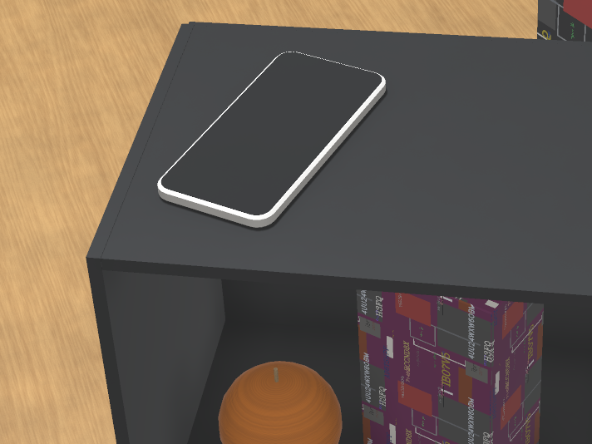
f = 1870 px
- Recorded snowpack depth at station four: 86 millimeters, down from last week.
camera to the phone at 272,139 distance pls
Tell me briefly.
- Estimated at 1042 millimeters.
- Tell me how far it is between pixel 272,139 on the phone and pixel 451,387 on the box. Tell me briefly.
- ~193 millimeters
